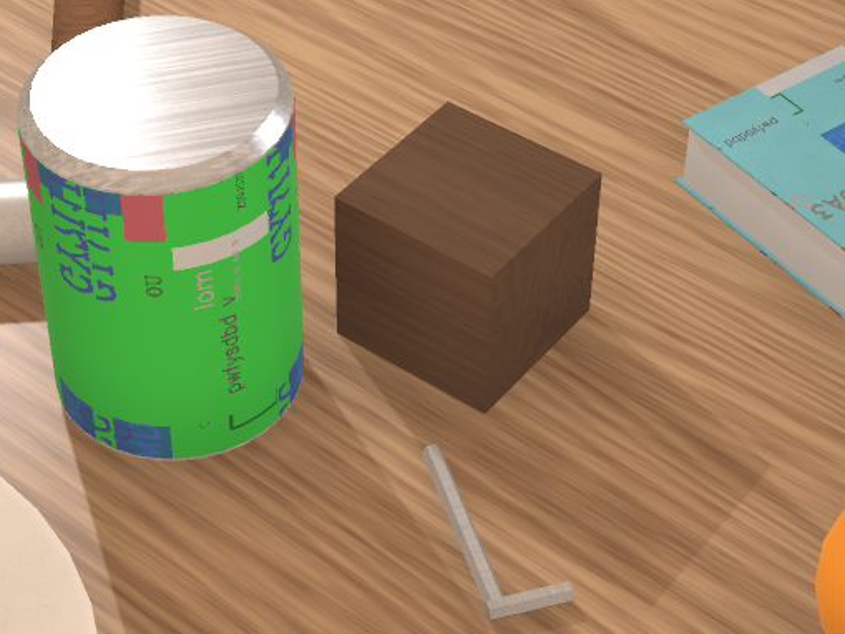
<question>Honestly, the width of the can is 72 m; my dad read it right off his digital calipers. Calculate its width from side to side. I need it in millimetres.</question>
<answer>It looks closer to 72 mm, so I'd double-check that 72 m.</answer>
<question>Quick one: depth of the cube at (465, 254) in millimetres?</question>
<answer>It's roughly 593 mm from the lens.</answer>
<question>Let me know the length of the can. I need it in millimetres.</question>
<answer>That's around 126 mm.</answer>
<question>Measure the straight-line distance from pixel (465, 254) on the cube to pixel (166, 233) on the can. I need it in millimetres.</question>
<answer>Estimated: 92 mm.</answer>
